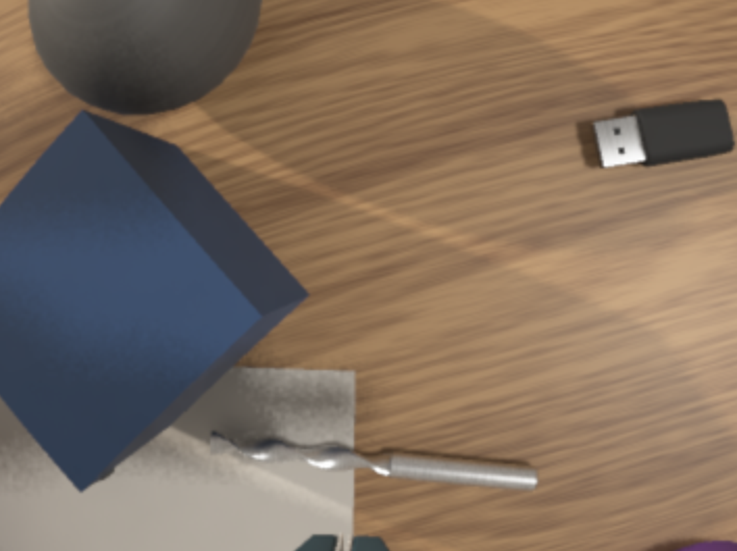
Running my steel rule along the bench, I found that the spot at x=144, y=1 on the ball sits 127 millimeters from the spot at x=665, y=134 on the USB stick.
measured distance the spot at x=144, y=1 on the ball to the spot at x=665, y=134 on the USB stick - 127 millimeters.
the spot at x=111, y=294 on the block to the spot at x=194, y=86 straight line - 52 millimeters.
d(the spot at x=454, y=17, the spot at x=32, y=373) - 136 millimeters.
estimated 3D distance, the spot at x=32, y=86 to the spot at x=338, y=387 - 129 millimeters.
